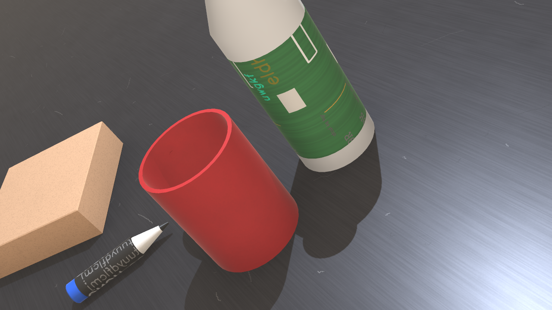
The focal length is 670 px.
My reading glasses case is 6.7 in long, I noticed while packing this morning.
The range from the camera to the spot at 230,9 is 15.8 in.
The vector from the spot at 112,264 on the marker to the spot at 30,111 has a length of 16.3 in.
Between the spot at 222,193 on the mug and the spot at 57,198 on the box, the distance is 9.4 in.
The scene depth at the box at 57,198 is 23.2 in.
